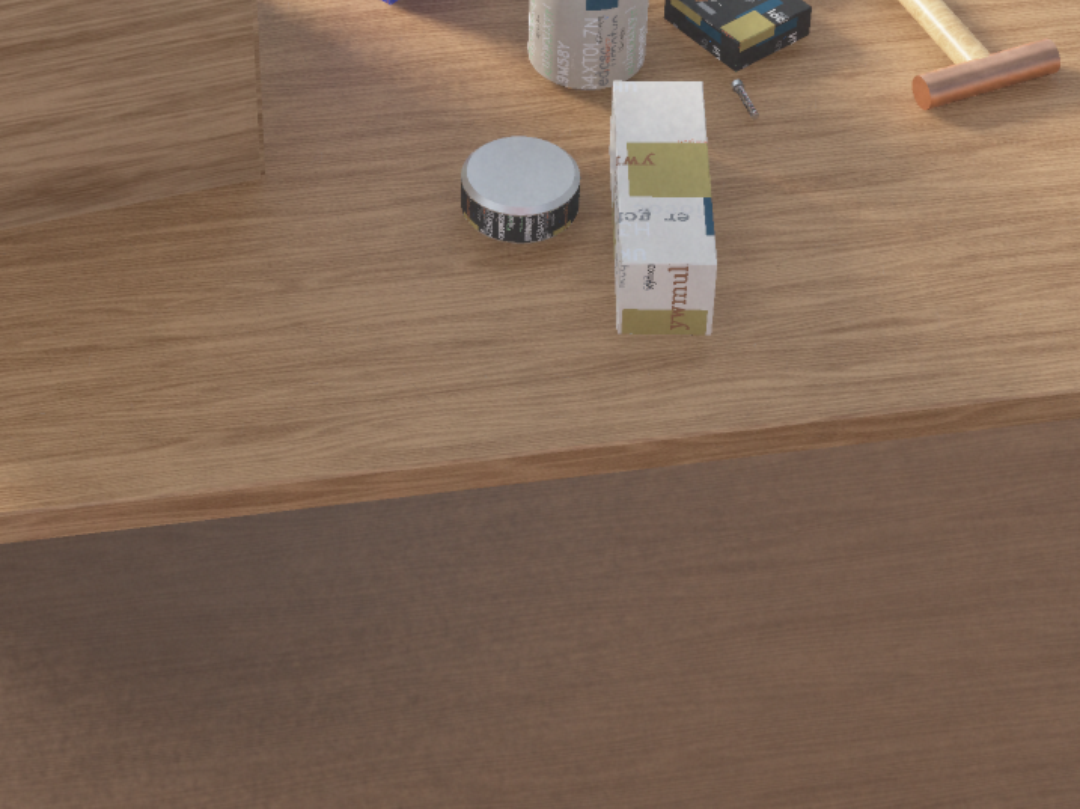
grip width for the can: 0.08 m
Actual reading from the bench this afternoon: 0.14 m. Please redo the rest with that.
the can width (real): 0.14 m
